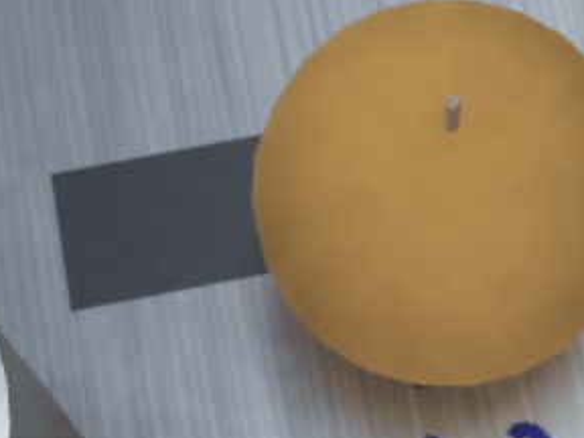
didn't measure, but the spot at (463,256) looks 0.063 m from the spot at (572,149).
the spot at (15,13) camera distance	0.382 m
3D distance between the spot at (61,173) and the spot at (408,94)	0.094 m
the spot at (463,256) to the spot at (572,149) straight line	0.026 m
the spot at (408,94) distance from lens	0.302 m
